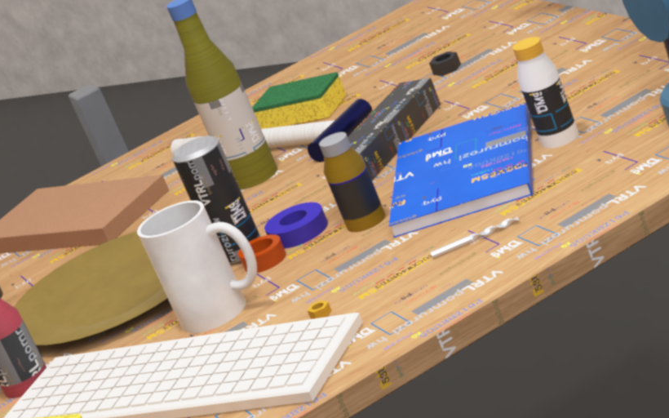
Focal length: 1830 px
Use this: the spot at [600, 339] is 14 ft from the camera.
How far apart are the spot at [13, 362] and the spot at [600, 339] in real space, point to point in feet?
~6.9 ft
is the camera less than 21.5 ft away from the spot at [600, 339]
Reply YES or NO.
YES
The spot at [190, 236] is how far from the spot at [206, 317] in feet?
~0.4 ft
